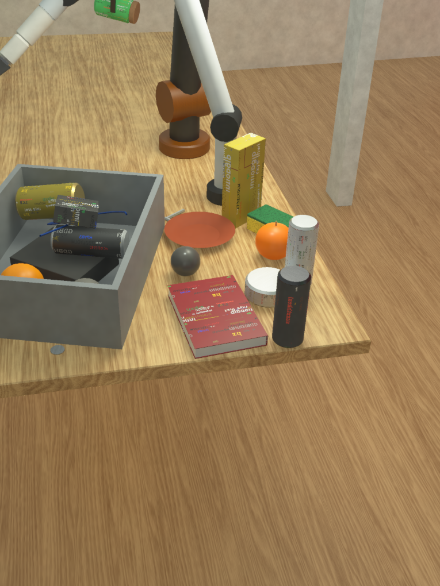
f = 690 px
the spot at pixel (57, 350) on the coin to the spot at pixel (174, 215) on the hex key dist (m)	0.475
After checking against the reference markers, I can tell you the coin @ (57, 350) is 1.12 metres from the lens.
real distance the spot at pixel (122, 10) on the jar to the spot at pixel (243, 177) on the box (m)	0.774
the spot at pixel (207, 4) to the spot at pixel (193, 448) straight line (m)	1.075
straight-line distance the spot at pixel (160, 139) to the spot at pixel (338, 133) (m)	1.232
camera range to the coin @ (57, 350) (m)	1.12
